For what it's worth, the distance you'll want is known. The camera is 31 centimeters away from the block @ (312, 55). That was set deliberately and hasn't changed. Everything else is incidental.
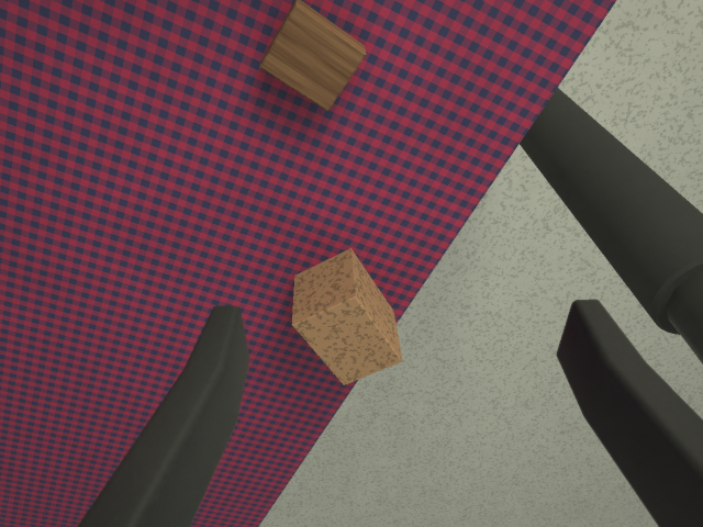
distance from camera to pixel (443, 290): 131 centimeters
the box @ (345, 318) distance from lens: 38.1 centimeters
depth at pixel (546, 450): 173.5 centimeters
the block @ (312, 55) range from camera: 31 centimeters
